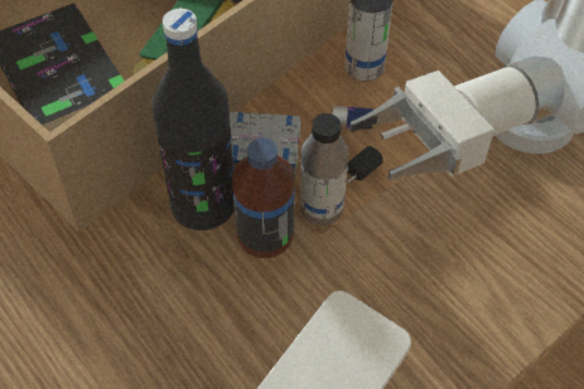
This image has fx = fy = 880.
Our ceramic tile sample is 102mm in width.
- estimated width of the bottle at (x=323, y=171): 49mm
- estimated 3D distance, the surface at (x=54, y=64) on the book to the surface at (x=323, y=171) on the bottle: 407mm
